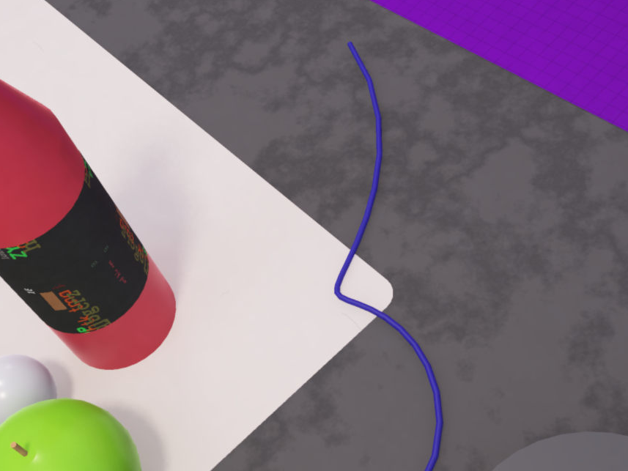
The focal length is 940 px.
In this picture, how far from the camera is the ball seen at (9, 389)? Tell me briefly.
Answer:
17 inches.
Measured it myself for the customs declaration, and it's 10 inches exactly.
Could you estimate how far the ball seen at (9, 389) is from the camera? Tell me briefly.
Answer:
According to the information above, 10 inches.
